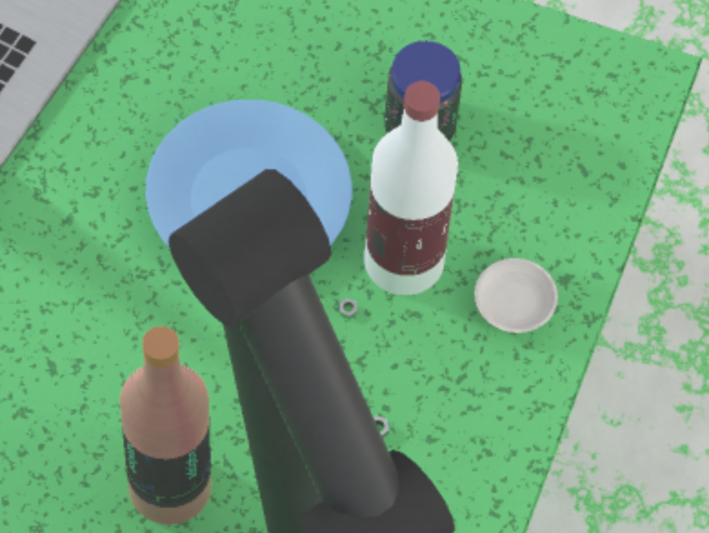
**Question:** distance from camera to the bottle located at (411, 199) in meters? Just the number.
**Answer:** 2.48

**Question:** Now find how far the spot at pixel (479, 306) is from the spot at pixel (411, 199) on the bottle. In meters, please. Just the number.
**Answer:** 0.19

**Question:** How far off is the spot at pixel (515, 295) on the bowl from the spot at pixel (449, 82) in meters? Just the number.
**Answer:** 0.21

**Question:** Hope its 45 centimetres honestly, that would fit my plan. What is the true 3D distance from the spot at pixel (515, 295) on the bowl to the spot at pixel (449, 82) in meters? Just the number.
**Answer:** 0.21

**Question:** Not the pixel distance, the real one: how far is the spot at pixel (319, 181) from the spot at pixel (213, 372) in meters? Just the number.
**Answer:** 0.22

